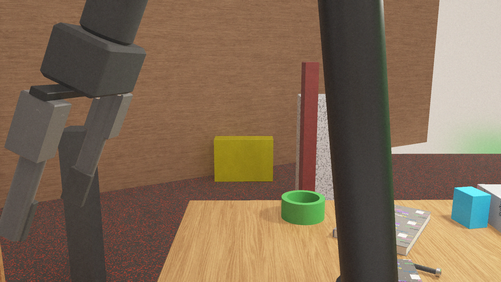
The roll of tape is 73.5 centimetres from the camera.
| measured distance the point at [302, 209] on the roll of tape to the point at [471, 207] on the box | 29.1 centimetres |
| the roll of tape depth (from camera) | 73.5 centimetres |
